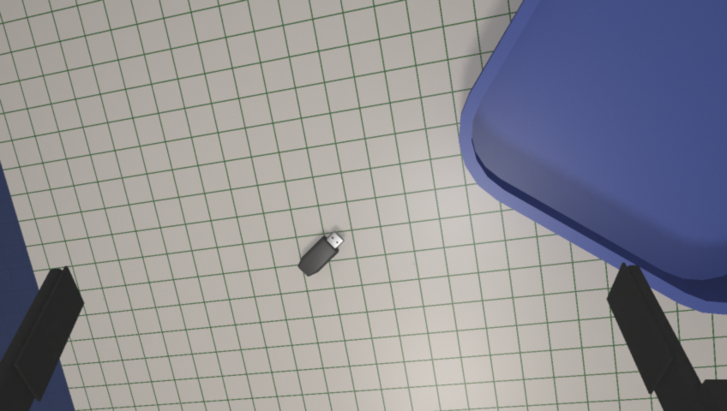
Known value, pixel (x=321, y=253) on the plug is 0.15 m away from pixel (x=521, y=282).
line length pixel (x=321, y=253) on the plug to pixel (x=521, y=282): 0.15 m
